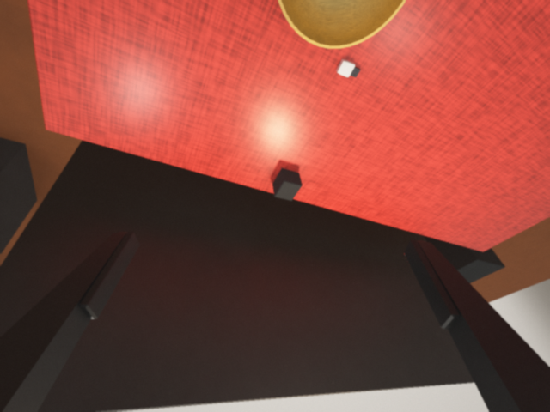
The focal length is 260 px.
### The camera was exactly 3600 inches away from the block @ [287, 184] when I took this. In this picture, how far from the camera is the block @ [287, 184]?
Roughly 19 inches. The 3600 inches figure must have the wrong number or unit.

